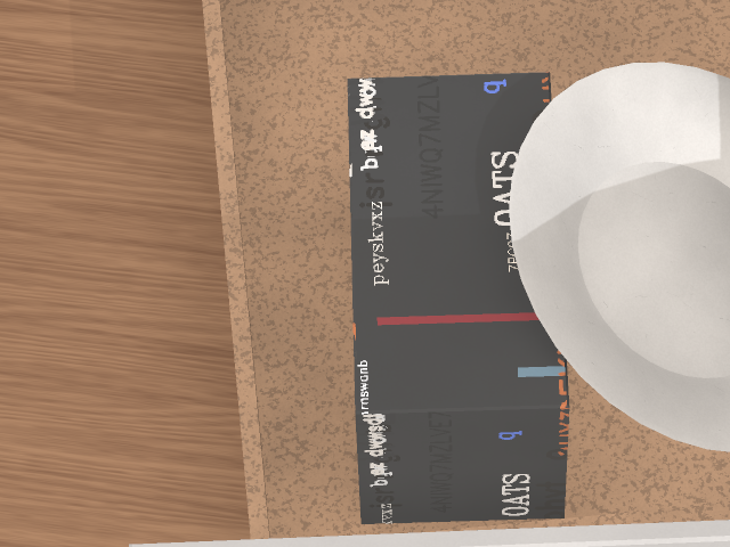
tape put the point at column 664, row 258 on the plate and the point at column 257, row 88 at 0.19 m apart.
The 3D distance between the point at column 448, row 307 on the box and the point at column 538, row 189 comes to 0.05 m.
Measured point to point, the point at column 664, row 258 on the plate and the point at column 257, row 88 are 0.19 m apart.
